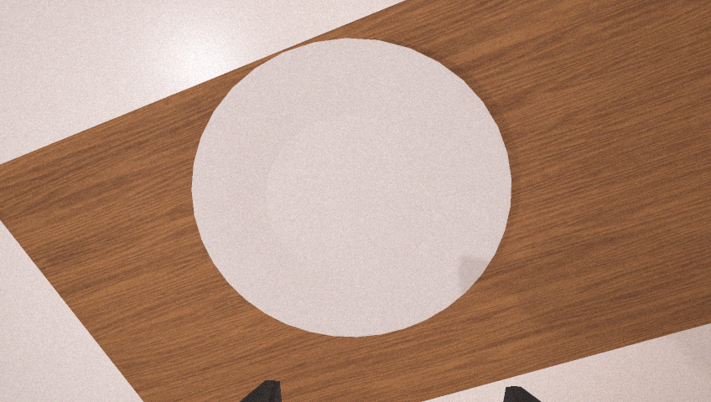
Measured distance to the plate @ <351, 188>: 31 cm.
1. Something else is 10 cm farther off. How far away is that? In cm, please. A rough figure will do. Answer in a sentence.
That comes to 41 cm.
